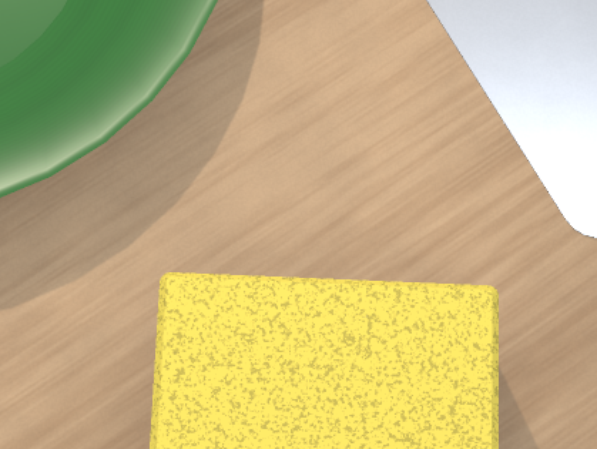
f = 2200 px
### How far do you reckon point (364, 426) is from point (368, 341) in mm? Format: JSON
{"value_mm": 24}

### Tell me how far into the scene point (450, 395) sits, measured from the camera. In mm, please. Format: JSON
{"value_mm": 586}

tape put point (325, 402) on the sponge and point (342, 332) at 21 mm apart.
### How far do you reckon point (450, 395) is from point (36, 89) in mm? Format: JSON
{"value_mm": 165}

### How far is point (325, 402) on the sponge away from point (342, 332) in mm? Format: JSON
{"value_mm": 21}

